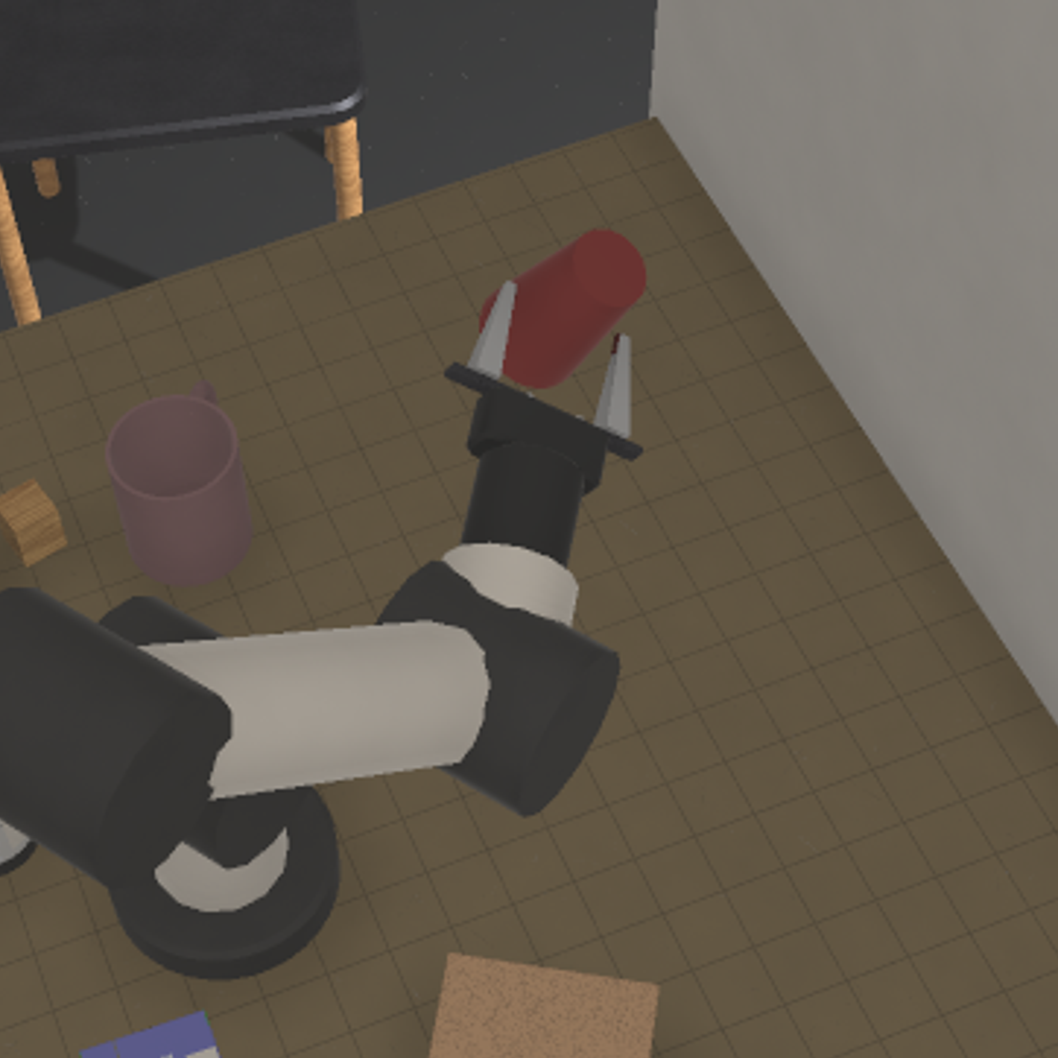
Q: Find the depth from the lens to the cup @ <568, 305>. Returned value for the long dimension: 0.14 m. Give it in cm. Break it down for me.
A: True span ≈ 14.0 cm, as given
Opposite edges: (503, 369), (621, 238)
Span in pixels = √((621 - 503)² + (369 - 238)²) = 176 px
Focal length ≈ 2180 px
Distance = focal length · true span / span in pixels = 2180 · 14.0 / 176 = 173.4 cm
